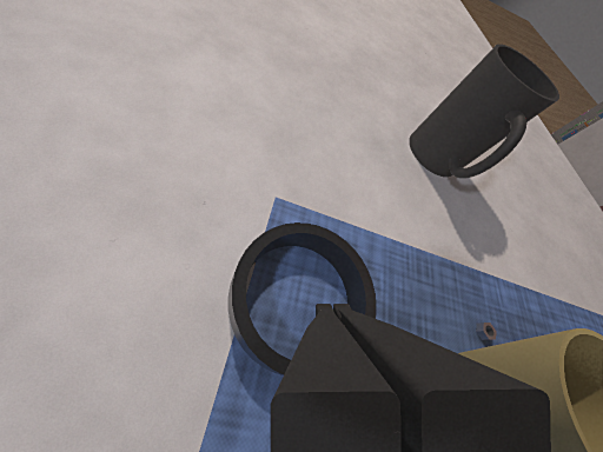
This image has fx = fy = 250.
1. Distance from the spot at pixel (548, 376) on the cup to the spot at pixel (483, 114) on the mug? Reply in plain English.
The distance is about 20.3 centimetres.
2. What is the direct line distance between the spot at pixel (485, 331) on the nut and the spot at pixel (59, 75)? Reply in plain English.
37.9 centimetres or so.
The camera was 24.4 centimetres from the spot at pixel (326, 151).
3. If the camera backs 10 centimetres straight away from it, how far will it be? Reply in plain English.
That comes to 34.4 centimetres.
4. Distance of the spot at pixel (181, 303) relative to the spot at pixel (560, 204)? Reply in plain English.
Straight line: 48.5 centimetres.
